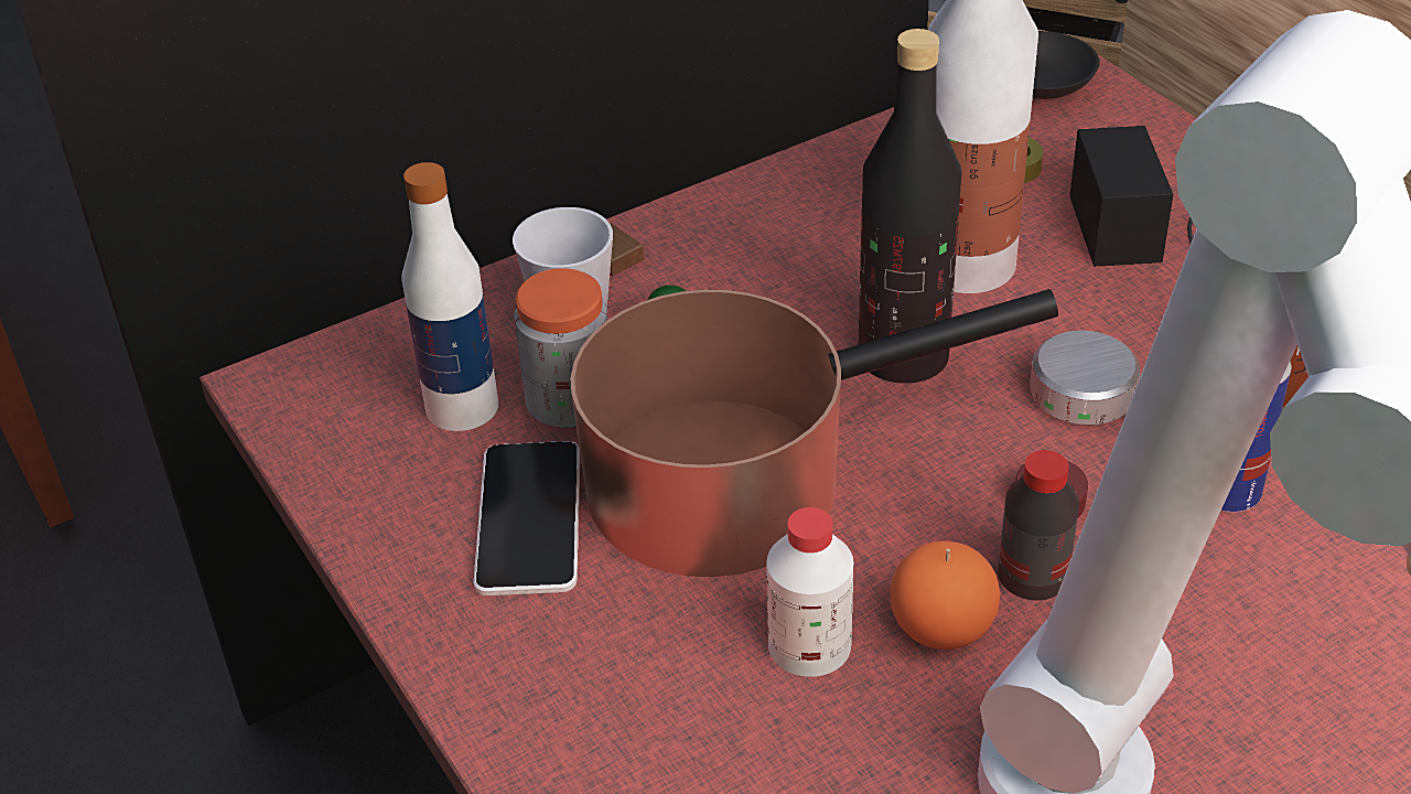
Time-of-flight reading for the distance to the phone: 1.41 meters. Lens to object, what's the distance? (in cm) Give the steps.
Depth = 141.0 cm (your figure)
There's nothing to calculate: the depth is 141.0 cm.
